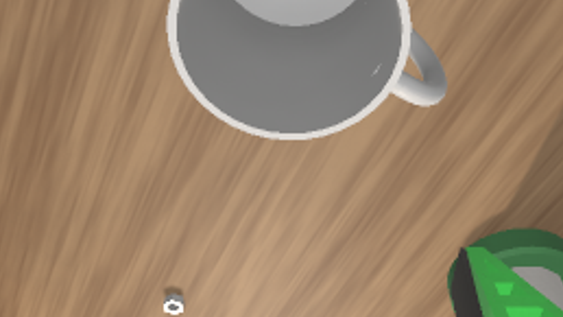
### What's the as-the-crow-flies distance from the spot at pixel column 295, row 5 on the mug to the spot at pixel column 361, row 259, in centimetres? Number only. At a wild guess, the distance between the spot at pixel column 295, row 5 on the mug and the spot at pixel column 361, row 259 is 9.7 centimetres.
18.8

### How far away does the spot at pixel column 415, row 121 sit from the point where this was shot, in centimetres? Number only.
35.1

